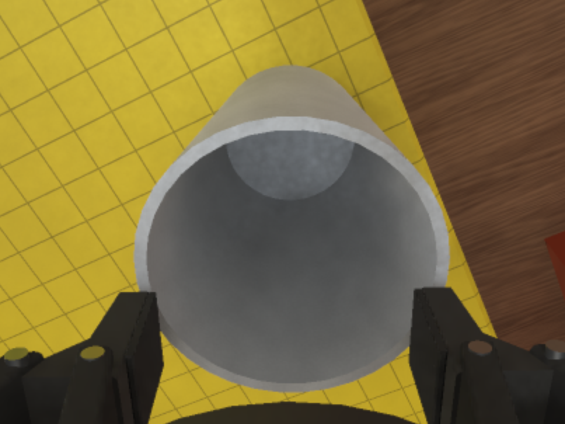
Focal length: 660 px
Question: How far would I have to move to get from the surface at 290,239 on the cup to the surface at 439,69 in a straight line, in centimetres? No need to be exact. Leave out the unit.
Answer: 95

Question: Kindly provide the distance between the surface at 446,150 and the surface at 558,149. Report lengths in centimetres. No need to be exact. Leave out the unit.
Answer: 19

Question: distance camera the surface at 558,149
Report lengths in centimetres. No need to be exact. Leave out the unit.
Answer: 117

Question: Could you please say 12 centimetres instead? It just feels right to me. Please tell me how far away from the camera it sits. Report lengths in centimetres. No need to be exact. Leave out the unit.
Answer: 117

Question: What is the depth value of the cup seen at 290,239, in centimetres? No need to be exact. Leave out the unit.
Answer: 23

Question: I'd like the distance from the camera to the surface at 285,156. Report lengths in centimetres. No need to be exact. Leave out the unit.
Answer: 25

